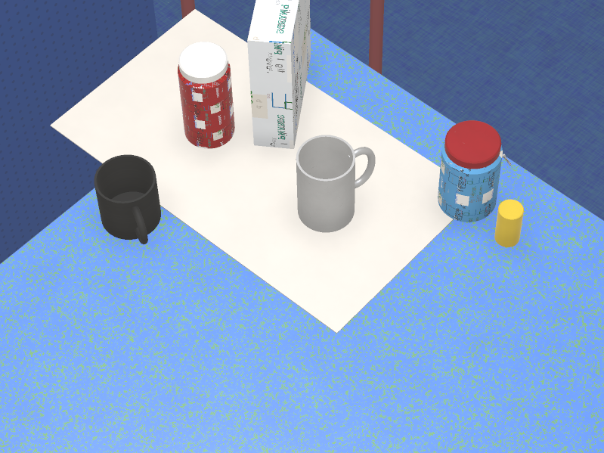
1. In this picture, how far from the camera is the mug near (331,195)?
2.09 m
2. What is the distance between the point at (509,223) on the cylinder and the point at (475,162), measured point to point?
0.1 m
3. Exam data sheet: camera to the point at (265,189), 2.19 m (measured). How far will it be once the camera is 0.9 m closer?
1.29 m
